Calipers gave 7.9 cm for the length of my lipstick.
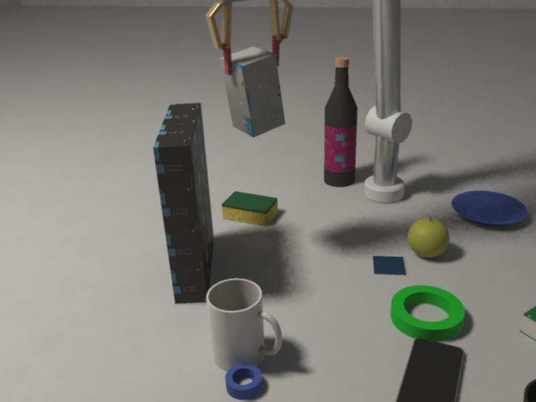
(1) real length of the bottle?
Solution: 30.5 cm
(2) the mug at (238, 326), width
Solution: 9.6 cm
